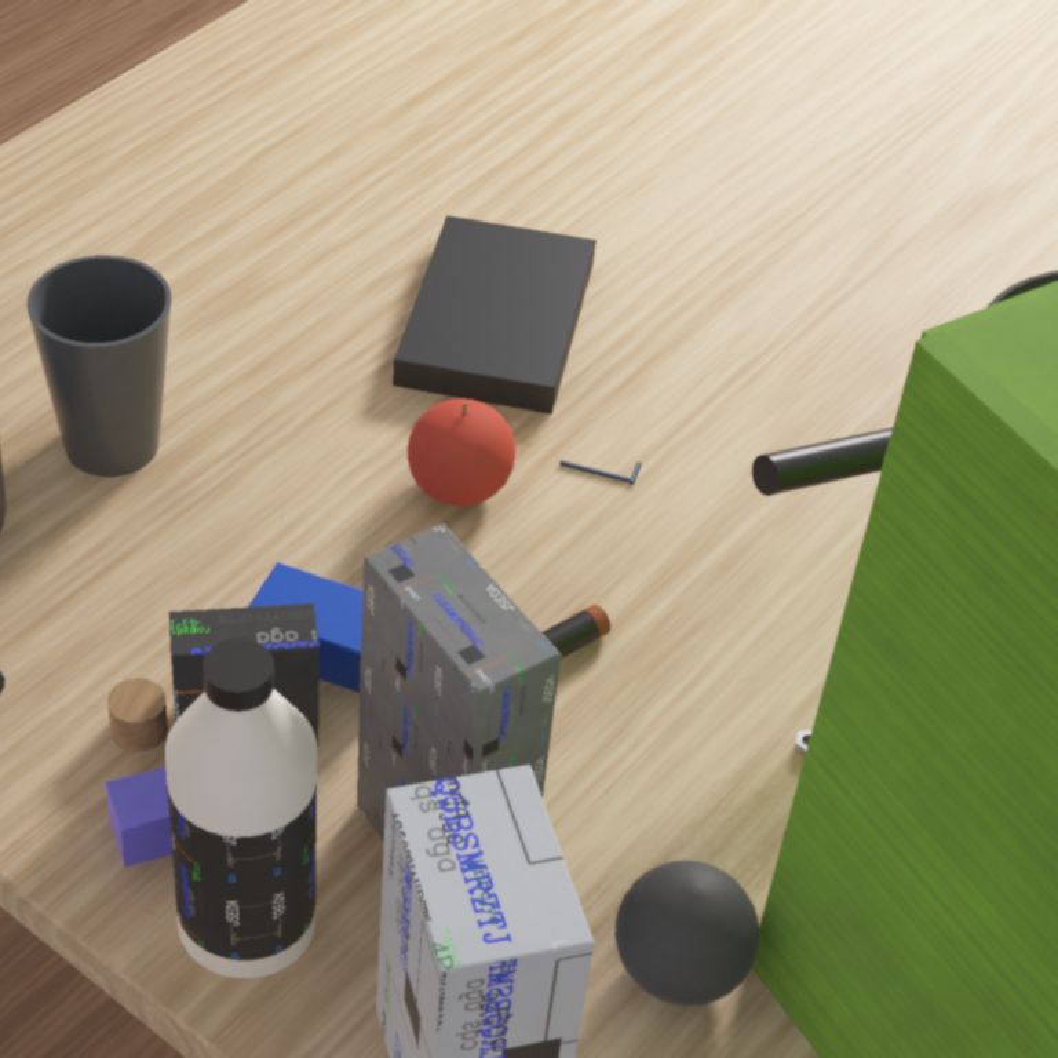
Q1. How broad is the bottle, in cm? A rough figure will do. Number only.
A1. 6

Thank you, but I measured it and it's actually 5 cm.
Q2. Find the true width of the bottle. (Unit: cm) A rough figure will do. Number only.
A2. 5

